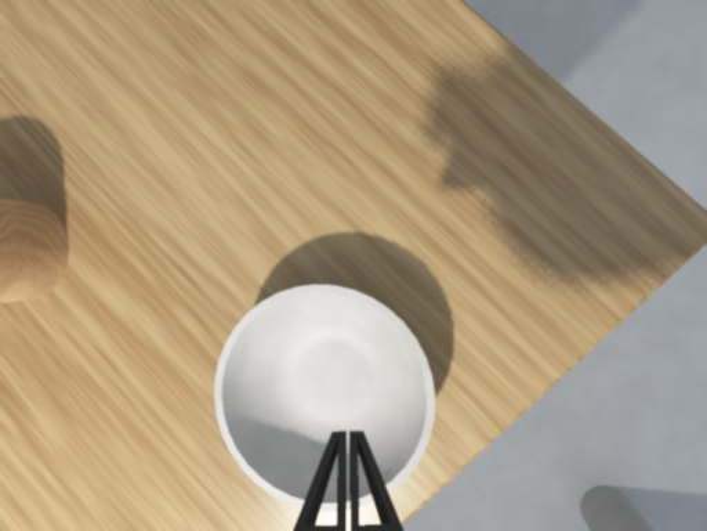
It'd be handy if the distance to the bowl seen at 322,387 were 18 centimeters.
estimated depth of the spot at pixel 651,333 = 87.3 centimeters
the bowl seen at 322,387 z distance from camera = 20.3 centimeters
